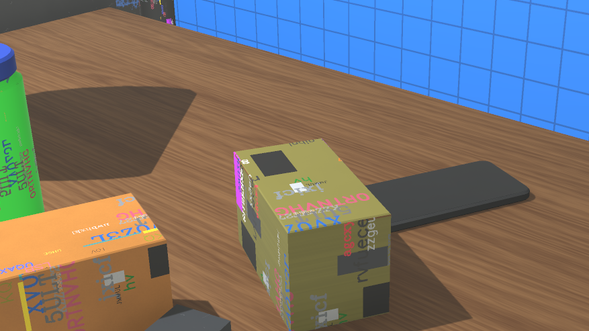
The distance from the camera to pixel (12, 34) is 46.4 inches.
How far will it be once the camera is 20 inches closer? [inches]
That would be 26.4 inches.
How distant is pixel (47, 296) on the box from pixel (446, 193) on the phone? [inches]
Straight line: 13.4 inches.
